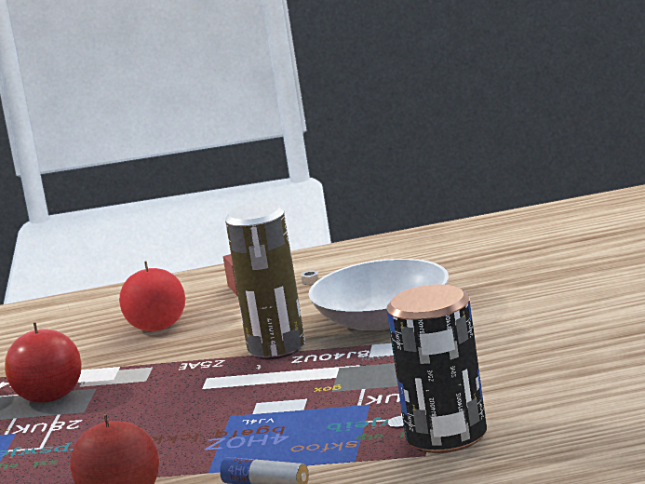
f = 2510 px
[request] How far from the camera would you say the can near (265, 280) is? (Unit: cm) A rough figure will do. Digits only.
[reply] 221
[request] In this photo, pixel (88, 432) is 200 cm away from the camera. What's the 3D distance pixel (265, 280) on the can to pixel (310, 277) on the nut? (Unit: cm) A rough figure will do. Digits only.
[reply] 20
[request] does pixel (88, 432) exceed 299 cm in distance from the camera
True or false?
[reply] false
